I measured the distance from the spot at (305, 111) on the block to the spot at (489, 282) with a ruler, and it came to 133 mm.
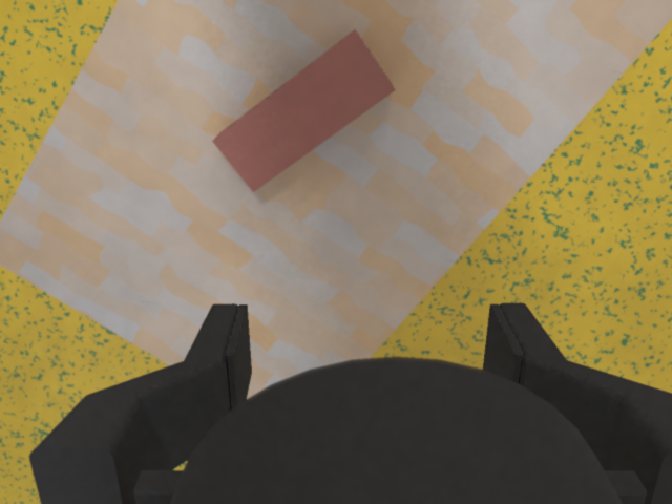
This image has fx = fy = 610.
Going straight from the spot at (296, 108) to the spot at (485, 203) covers 105 mm.
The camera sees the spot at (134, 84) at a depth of 283 mm.
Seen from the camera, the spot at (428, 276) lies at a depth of 319 mm.
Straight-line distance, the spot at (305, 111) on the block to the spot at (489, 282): 133 mm.
